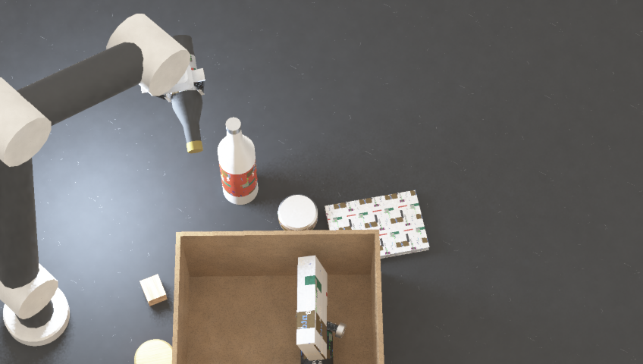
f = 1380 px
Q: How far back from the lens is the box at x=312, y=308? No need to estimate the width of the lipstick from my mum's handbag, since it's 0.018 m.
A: 2.69 m
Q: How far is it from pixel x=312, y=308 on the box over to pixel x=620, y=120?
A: 0.88 m
